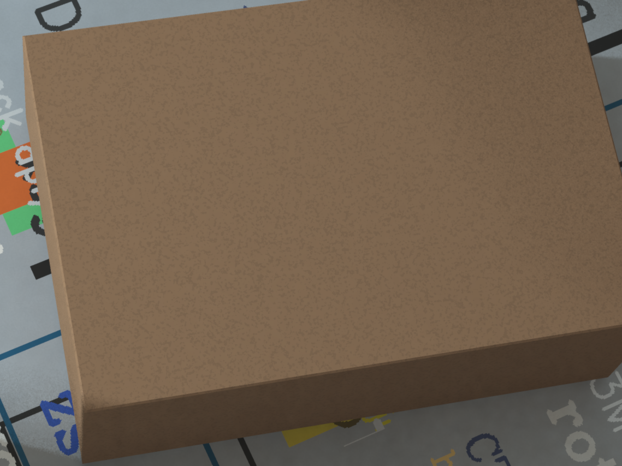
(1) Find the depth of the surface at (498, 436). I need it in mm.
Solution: Looks like 872 mm.
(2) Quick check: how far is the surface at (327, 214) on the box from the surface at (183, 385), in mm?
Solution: ~92 mm
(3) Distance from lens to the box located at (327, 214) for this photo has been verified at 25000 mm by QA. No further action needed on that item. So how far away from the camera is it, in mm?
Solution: 25000 mm can't be right. It looks like about 807 mm.
